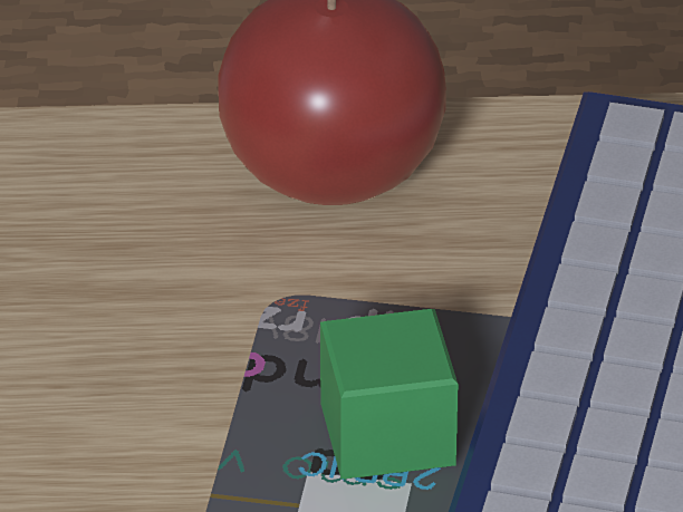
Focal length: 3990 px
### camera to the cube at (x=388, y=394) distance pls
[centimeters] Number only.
104.3

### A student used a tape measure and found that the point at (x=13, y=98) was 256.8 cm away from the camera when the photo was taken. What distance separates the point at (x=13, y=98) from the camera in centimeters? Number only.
256.8

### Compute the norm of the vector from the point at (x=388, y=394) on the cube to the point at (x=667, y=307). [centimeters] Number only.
9.2

